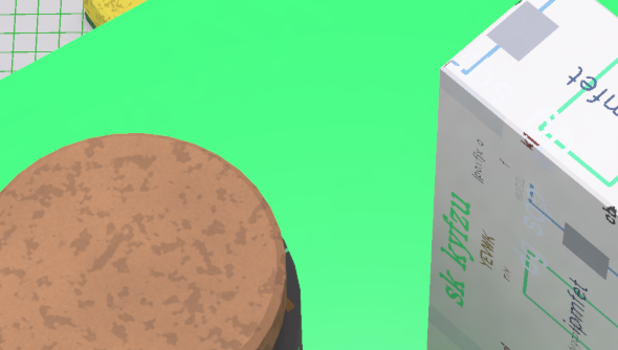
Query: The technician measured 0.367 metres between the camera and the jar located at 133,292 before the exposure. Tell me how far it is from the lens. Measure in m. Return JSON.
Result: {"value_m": 0.367}
